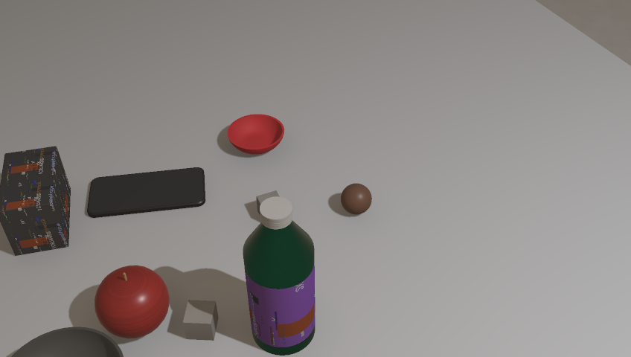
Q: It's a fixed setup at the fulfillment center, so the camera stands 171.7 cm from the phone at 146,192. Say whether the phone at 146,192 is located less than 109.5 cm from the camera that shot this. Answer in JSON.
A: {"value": false}
